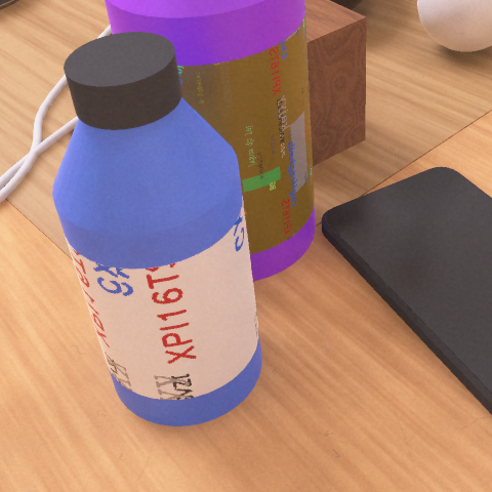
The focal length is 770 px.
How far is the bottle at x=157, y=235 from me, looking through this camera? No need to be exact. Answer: 21 cm.
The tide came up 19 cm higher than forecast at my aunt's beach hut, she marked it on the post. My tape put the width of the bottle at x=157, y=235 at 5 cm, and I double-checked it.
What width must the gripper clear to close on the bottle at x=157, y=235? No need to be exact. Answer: 5 cm.
